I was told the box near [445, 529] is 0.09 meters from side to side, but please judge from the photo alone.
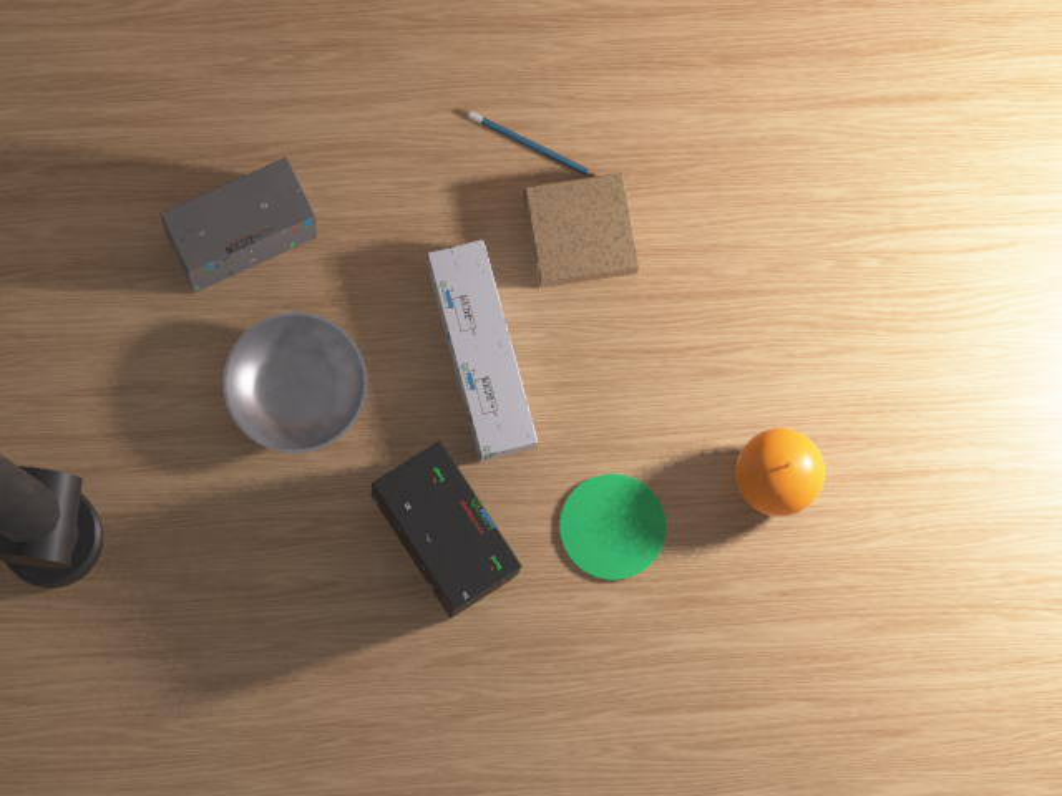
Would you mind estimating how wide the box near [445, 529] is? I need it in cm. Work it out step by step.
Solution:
Depth: about 228.3 cm
Edge pixels: (409, 552), (481, 505)
Span in the image = sqrt((481 - 409)^2 + (552 - 505)^2) = 86 px
Focal length: about 2680 px
Real span = depth * span in the image / focal length = 228.3 * 86 / 2680 = 7.3 cm
